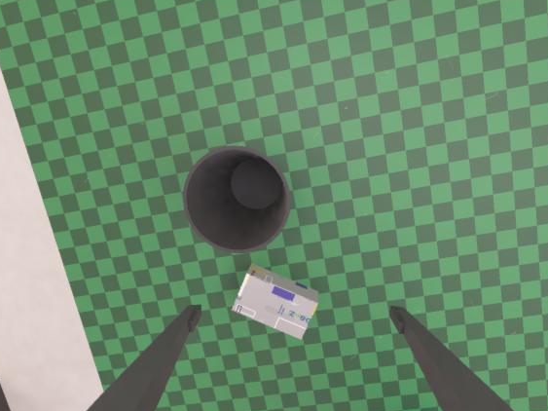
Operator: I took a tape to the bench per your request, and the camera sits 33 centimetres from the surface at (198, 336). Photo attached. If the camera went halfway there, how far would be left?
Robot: 16.5 centimetres
